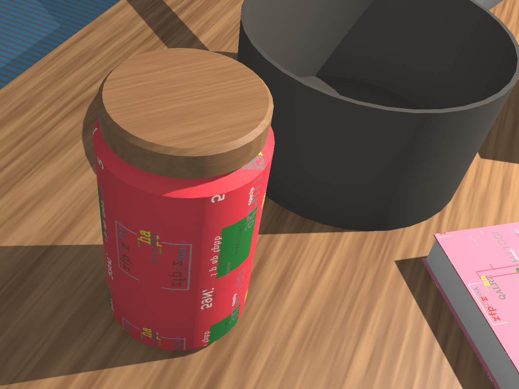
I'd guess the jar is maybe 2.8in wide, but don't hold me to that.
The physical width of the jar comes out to 2.7in.
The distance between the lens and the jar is 8.7in.
